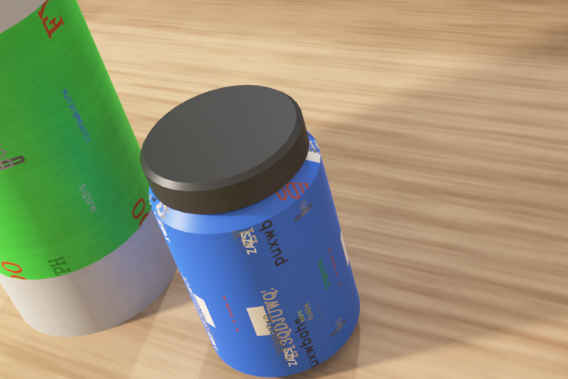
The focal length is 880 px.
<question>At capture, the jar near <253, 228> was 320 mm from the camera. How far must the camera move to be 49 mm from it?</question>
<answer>That would be 271 mm.</answer>
